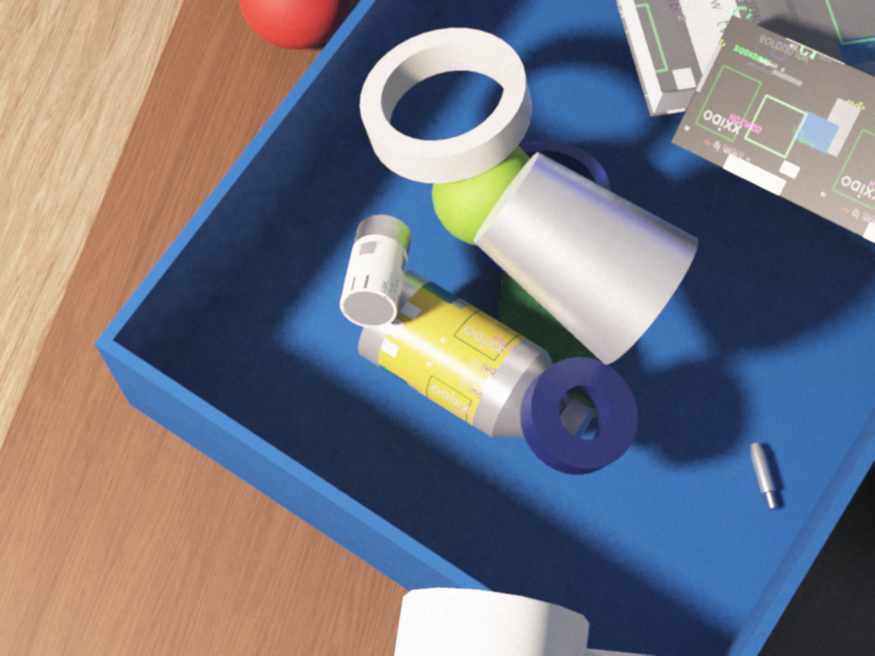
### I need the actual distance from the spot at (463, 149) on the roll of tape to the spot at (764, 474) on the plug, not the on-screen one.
276 millimetres

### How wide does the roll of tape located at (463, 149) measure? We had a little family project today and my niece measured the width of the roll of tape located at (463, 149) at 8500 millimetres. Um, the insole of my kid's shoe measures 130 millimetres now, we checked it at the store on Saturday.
That 8500 millimetres doesn't fit this picture. I'd estimate 100 millimetres.

